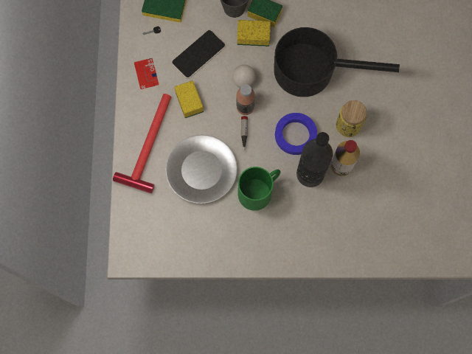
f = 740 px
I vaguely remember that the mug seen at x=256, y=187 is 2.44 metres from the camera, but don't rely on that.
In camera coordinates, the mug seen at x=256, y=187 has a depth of 1.99 metres.
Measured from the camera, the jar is 1.93 metres away.
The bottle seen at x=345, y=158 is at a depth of 1.88 metres.
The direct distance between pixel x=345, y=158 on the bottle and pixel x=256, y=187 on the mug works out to 0.26 metres.
